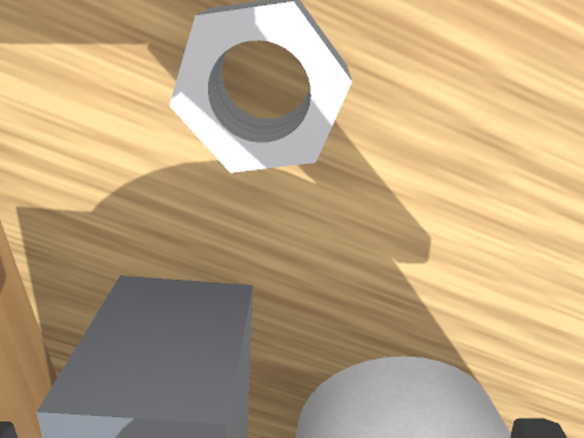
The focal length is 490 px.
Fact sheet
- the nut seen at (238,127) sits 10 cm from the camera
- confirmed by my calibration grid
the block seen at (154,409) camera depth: 9.6 cm
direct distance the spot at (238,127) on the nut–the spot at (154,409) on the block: 5.7 cm
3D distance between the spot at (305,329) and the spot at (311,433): 2.7 cm
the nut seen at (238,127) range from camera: 10 cm
